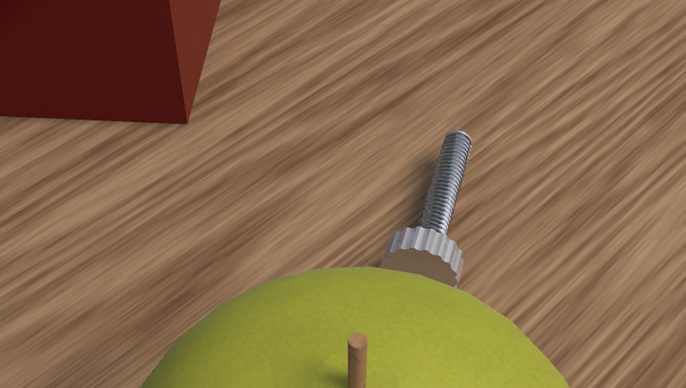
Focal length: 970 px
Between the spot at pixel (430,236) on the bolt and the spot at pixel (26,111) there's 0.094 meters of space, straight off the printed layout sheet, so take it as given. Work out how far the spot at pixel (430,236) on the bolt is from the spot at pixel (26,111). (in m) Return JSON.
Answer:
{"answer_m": 0.094}
